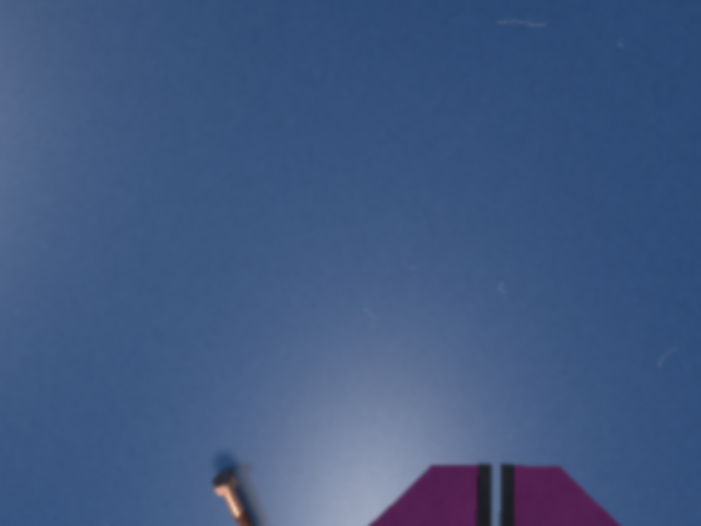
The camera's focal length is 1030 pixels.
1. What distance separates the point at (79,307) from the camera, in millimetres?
276 millimeters
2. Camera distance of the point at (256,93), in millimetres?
237 millimeters
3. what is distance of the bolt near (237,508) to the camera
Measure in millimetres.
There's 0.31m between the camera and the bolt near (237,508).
310 millimeters
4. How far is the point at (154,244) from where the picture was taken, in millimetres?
266 millimeters
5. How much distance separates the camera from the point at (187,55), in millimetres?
237 millimeters
